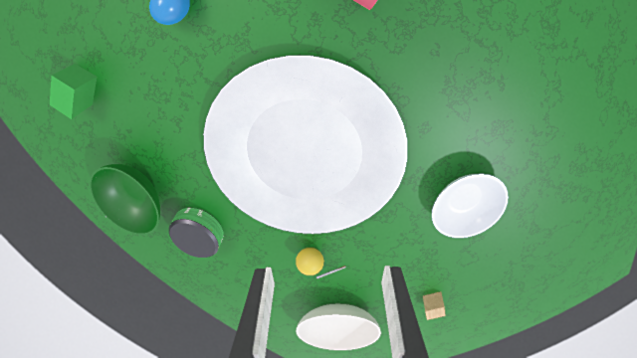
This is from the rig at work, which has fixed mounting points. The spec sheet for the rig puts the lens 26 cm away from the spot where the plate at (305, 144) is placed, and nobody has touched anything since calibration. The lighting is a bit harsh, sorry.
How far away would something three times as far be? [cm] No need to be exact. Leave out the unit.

78

